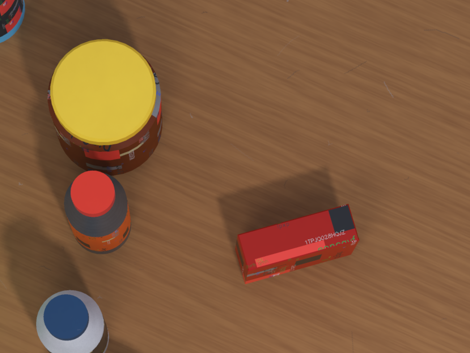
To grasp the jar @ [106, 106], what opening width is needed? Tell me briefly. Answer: Maybe 0.08 m.
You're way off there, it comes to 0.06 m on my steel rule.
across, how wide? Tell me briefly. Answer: Using the given value, 0.06 m.
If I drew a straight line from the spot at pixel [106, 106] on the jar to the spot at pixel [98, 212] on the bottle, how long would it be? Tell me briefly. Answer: Straight line: 0.06 m.
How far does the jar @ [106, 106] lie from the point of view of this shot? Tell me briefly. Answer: 0.99 m.
